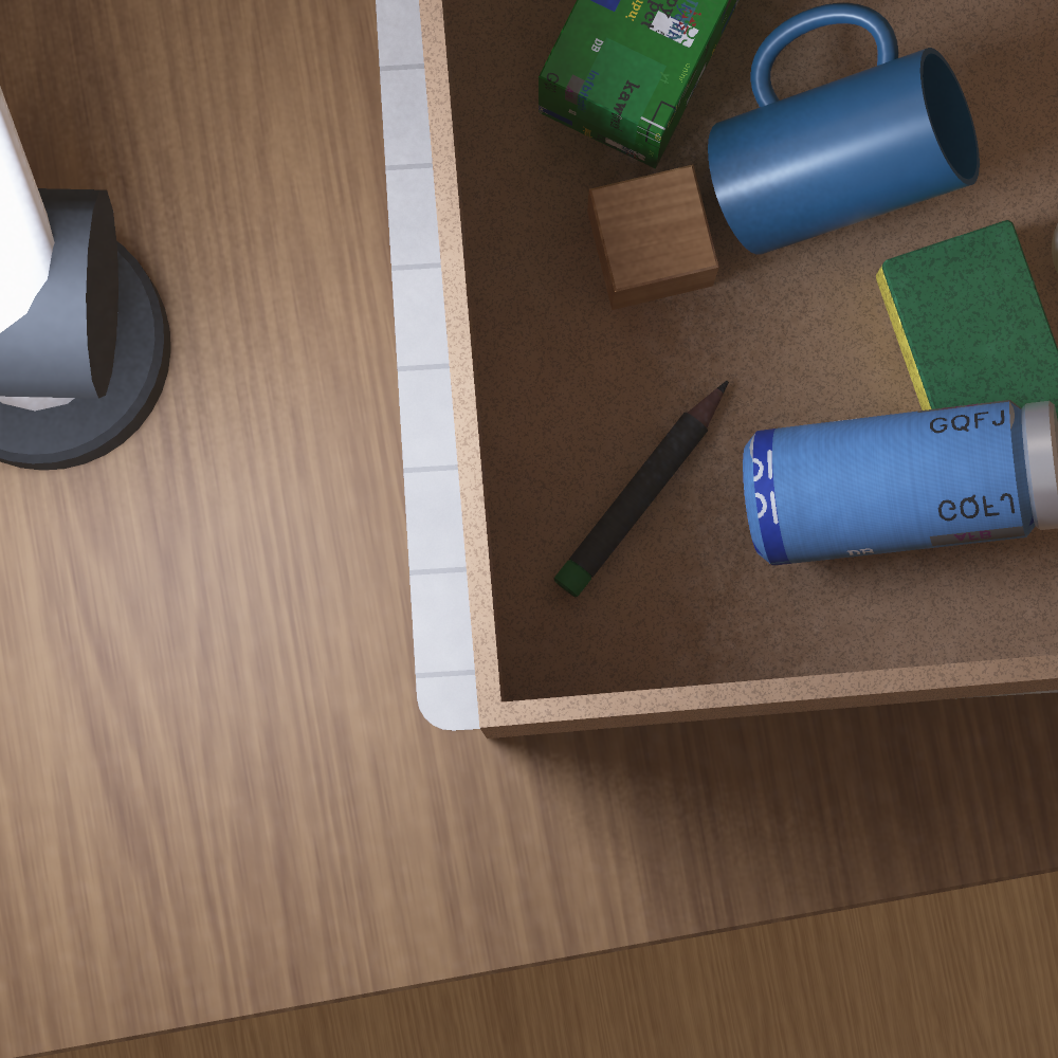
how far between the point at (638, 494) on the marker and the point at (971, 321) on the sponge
Approx. 0.18 m
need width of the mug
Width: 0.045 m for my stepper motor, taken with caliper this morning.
Approx. 0.13 m
